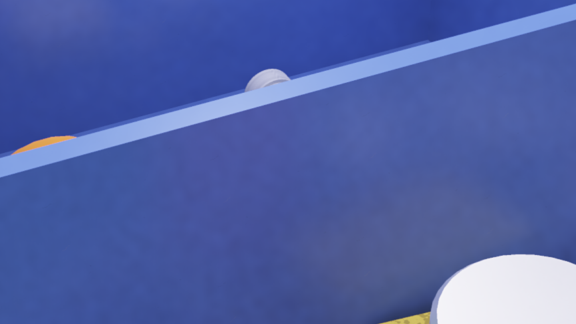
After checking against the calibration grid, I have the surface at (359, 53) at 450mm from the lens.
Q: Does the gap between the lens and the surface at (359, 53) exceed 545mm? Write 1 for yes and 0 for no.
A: 0
